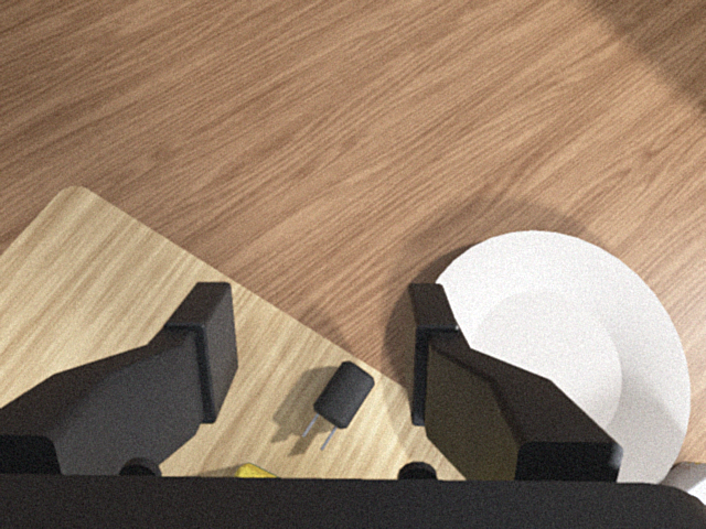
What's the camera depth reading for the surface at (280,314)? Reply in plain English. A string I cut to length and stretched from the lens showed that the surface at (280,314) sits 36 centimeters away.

It's 36 centimeters, as stated.

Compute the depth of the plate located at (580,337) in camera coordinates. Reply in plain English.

That's 37.5 centimeters.

